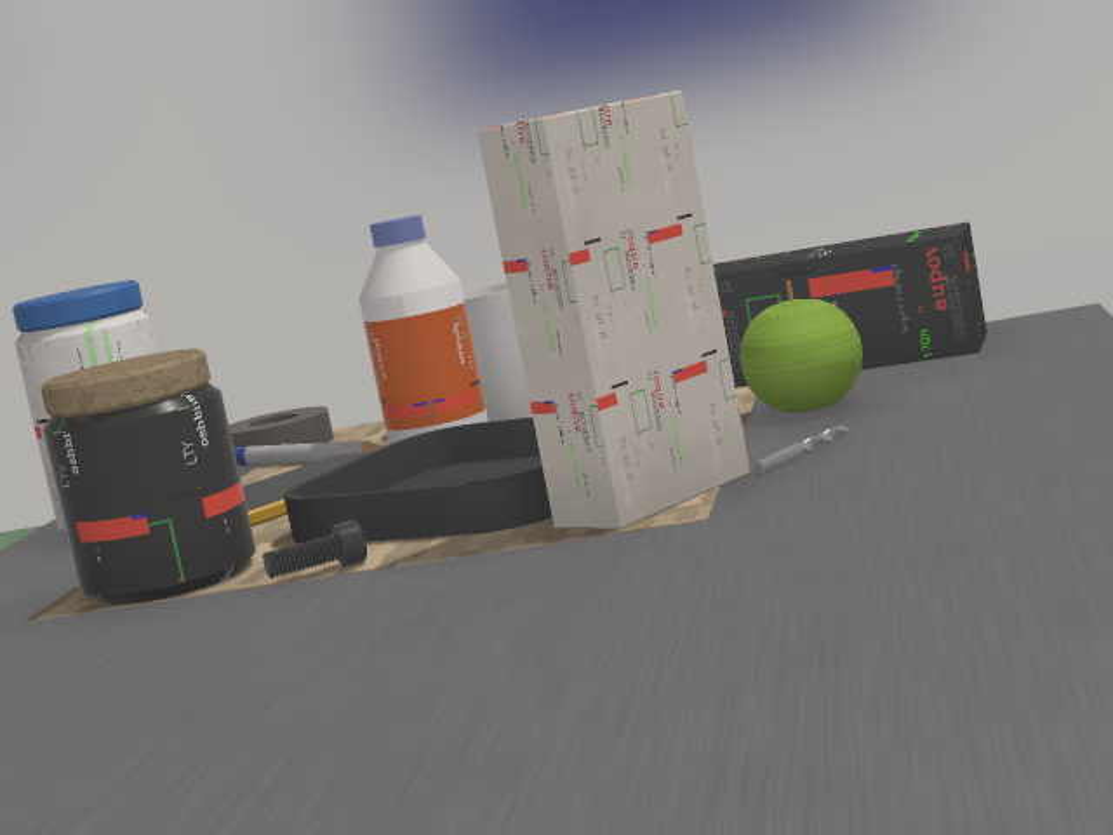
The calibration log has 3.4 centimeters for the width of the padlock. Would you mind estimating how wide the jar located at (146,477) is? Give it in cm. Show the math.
Distance from the camera ≈ 86.5 cm
Endpoints: (59, 497), (236, 458)
Apparent size = √((236 - 59)² + (497 - 458)²) = 181 px
Focal length ≈ 1970 px
Real size = distance from the camera · apparent size / focal length = 86.5 · 181 / 1970 = 7.9 cm
